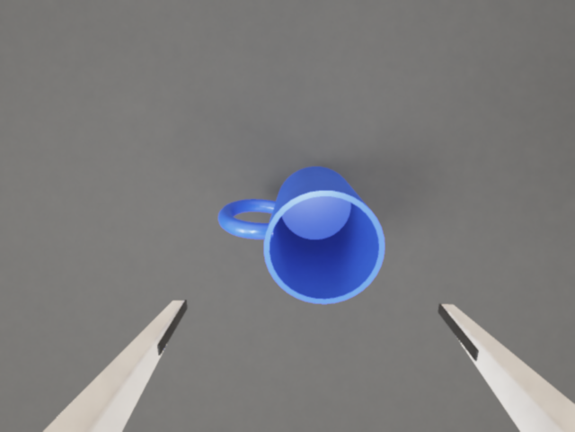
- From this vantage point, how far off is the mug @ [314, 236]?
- 0.295 m
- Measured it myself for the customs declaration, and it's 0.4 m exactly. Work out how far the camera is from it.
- 0.4 m
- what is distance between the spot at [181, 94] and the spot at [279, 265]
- 0.226 m
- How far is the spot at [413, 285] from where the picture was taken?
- 0.418 m
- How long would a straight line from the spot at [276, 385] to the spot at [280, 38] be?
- 0.444 m
